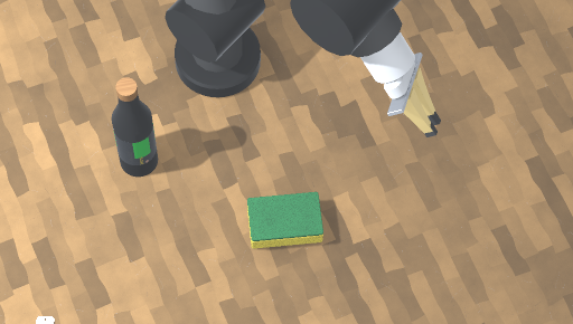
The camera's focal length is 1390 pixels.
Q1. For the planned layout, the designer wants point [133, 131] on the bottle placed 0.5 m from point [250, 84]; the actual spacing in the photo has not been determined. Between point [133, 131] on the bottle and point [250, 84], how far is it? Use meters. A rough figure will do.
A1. roughly 0.3 m

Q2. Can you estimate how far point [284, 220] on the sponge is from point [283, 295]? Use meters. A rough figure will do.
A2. I'd say 0.1 m.

